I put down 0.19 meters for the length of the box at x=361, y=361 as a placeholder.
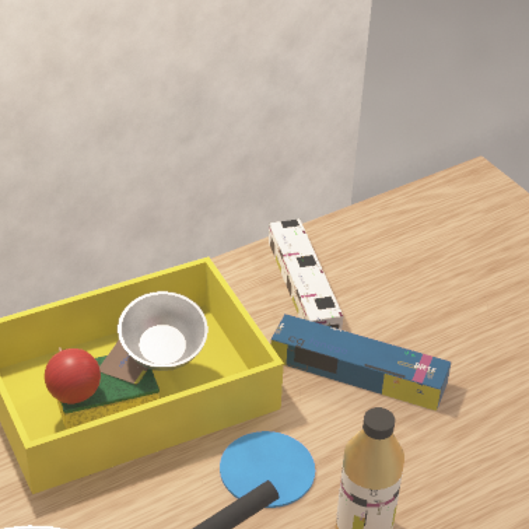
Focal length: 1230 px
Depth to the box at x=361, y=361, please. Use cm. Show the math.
Real span ≈ 20.9 cm
Endpoints: (272, 336), (446, 387)
Span in the image = √((446 - 272)² + (387 - 336)²) = 181 px
Distance = focal length · real span / span in the image = 1230 · 20.9 / 181 = 142.0 cm
